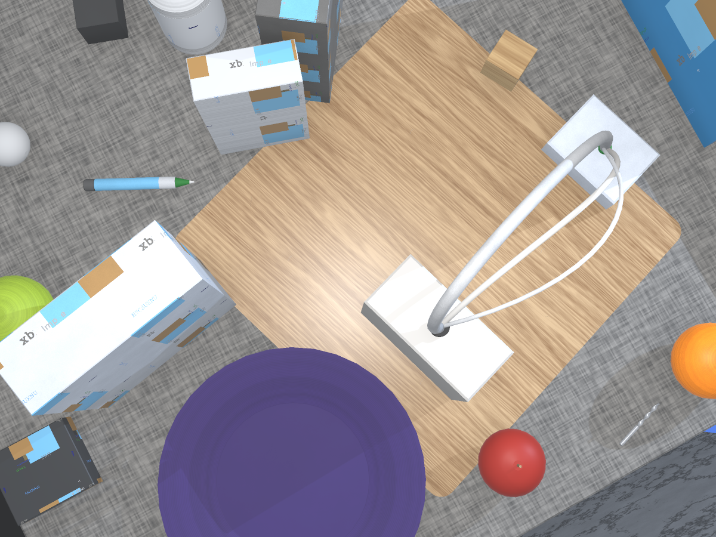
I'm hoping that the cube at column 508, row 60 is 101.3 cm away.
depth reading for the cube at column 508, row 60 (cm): 87.6
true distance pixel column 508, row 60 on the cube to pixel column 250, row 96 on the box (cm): 28.4
